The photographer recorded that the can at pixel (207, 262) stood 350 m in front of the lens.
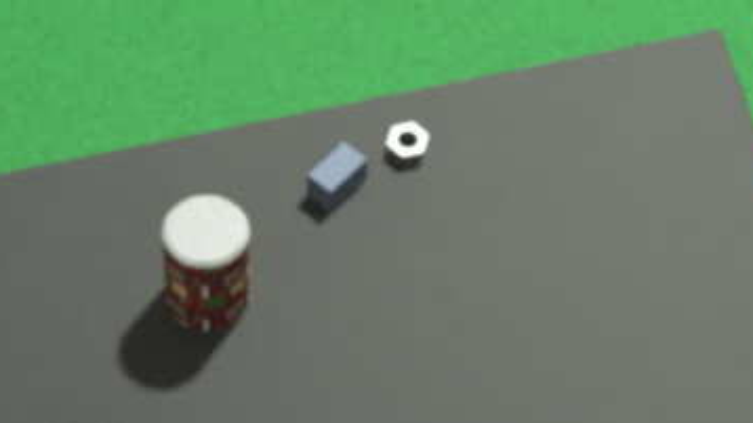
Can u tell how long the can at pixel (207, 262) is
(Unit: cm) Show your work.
350 m can't be right, so I'll go by the picture.
Distance ≈ 353.4 cm
Opposite edges: (206, 196), (206, 329)
Apparent size = 329 - 196 = 133 px
Focal length ≈ 4080 px
Real size = distance · apparent size / focal length = 353.4 · 133 / 4080 = 11.5 cm
